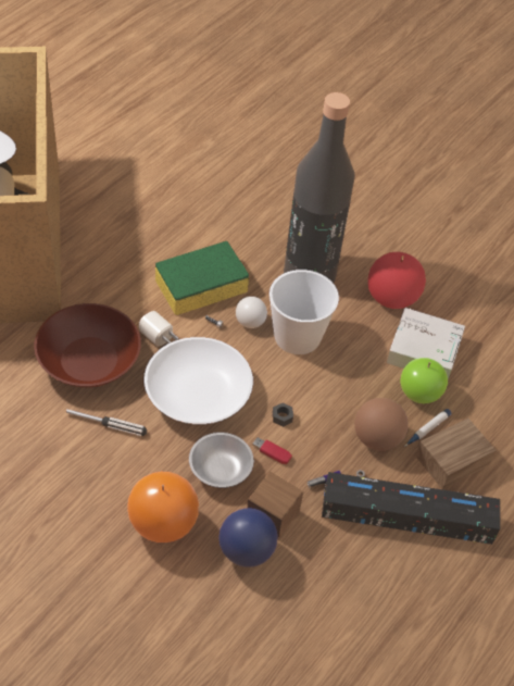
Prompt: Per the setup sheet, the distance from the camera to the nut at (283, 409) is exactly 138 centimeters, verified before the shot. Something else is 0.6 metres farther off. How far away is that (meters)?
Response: 1.98 metres

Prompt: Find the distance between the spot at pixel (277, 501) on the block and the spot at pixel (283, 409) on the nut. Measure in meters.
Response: 0.17 metres

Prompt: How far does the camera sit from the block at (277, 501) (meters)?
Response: 1.25 metres

